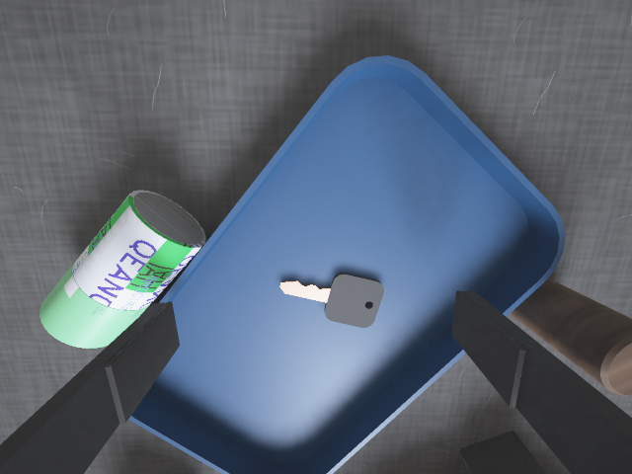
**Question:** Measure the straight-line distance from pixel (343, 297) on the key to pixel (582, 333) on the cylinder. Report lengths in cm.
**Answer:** 9.2 cm

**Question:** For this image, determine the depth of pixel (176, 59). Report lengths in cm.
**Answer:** 11.6 cm

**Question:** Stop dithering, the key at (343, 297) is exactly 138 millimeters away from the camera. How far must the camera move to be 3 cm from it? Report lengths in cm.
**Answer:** 10.8 cm

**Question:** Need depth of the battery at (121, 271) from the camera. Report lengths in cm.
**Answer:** 10.4 cm

